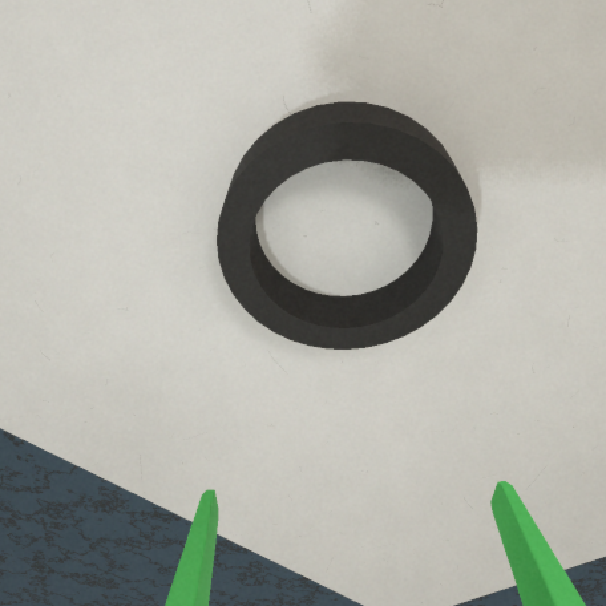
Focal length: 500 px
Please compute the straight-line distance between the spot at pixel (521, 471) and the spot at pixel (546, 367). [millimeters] roughly 95 millimetres
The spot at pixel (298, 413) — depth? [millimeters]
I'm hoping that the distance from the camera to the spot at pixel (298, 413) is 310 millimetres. Depth: 291 millimetres.
